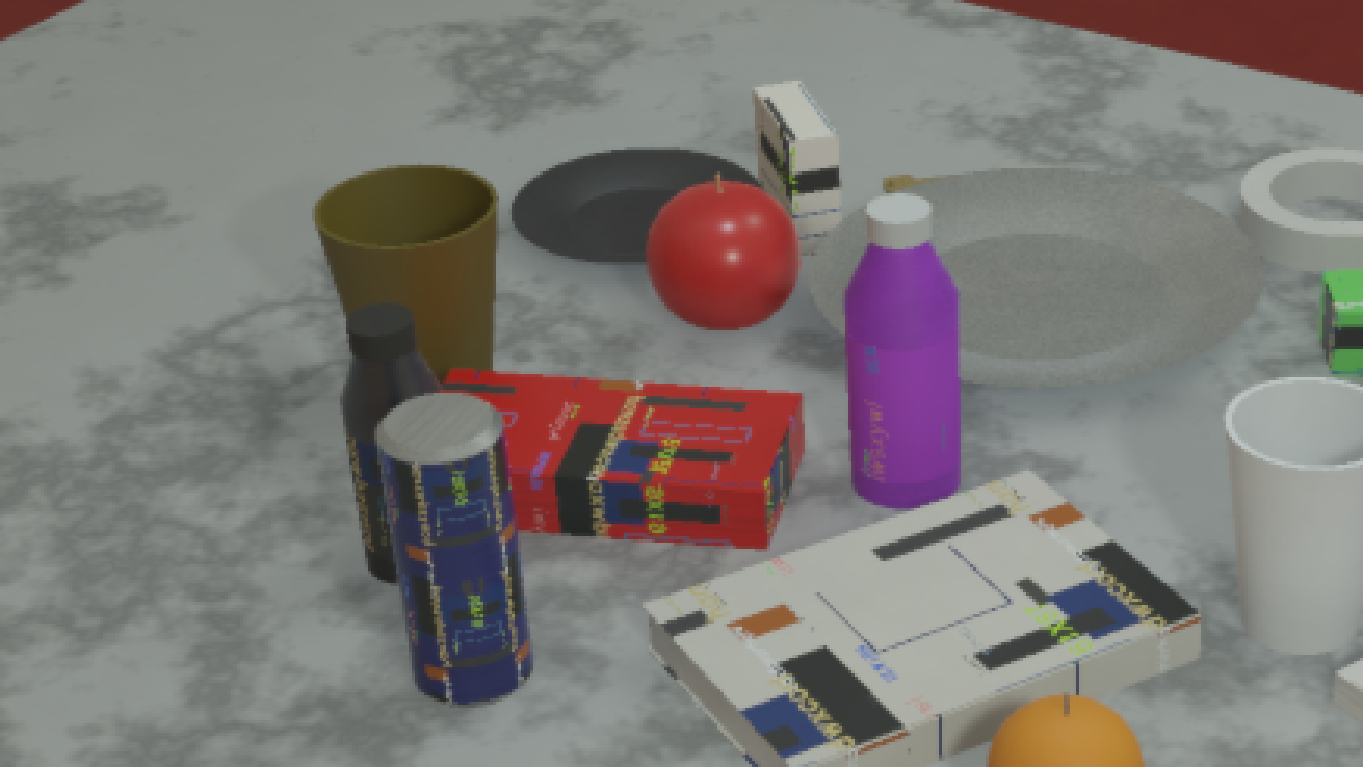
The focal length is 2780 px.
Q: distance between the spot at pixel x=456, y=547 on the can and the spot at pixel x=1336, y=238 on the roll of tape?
about 574 mm
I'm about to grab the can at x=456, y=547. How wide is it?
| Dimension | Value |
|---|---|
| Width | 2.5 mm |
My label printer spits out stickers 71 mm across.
That 2.5 mm doesn't fit this picture. I'd estimate 49 mm.
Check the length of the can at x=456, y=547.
about 138 mm
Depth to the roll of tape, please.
about 1525 mm
